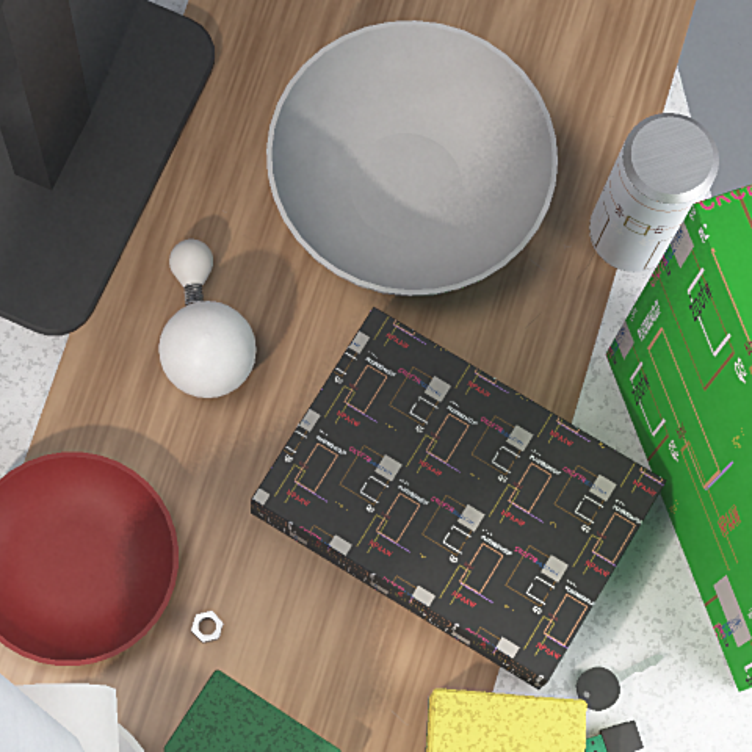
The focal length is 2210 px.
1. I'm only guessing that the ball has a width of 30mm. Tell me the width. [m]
~0.05 meters
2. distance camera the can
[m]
~1.2 meters
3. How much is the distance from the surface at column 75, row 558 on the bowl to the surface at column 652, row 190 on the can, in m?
~0.39 meters
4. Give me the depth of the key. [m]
~1.27 meters
